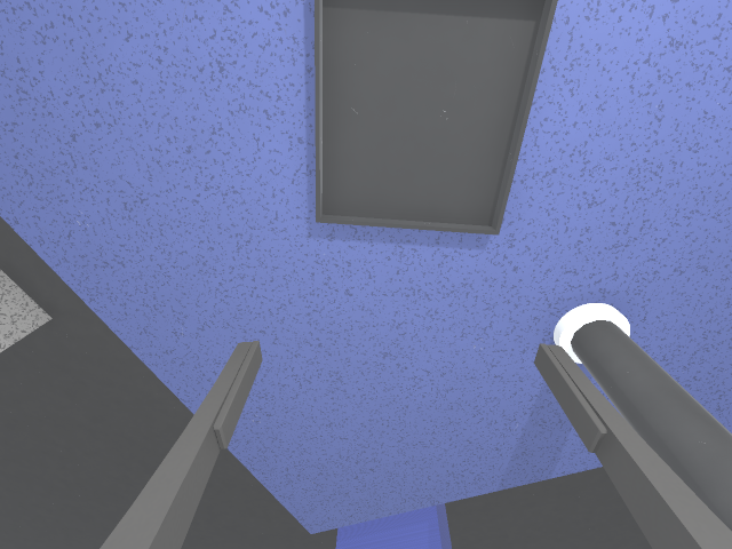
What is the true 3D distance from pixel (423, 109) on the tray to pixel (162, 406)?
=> Close to 1772mm.
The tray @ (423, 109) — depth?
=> Depth: 352mm.
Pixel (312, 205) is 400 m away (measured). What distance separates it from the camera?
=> 400 m can't be right. It looks like about 405mm.
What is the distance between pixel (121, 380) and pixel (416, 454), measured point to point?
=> About 1499mm, straight-line.
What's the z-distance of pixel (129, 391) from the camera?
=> It's 1544mm away.
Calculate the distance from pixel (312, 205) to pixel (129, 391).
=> The distance is about 1644mm.
